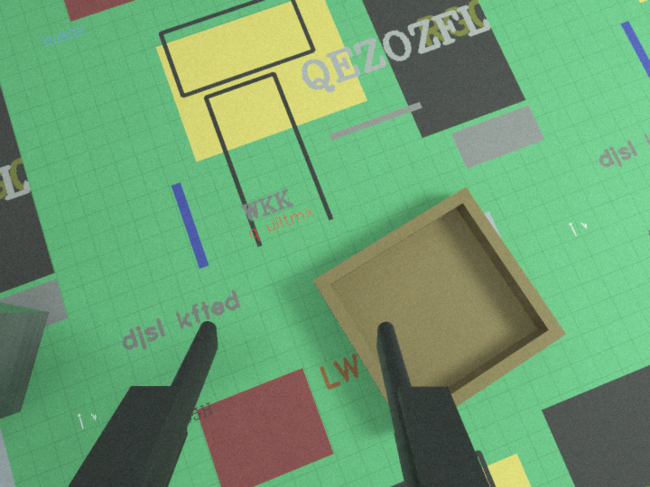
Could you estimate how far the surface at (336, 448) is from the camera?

234 mm

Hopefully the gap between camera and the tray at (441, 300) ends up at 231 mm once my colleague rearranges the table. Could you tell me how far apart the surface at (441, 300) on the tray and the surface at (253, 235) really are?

118 mm

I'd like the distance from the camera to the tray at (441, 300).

244 mm

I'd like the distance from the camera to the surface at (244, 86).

266 mm

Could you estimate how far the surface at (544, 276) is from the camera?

250 mm

